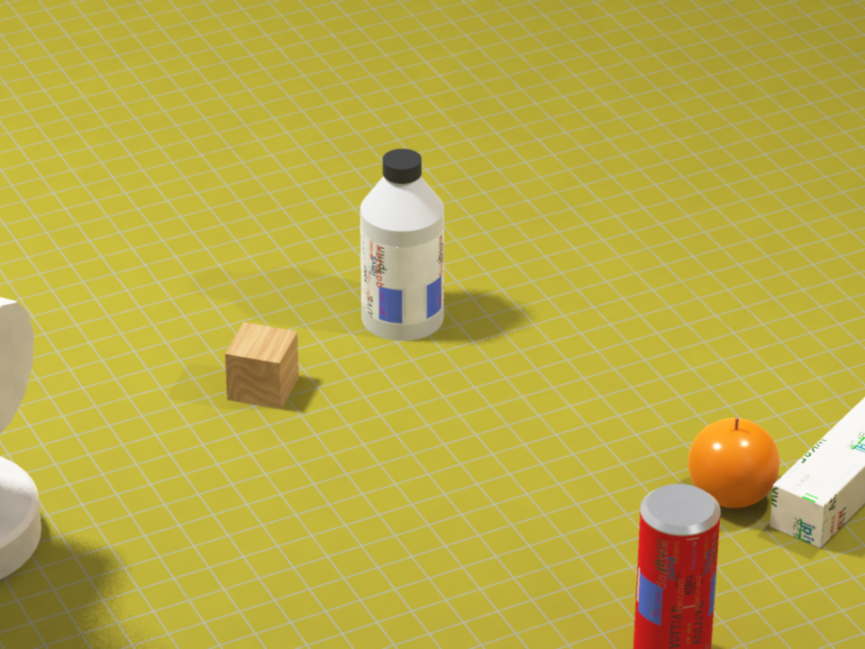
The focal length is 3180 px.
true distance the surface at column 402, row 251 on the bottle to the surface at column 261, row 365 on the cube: 0.14 m.
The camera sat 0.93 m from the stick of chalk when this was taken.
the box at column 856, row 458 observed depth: 2.3 m.
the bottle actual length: 0.15 m.
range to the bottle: 2.44 m.
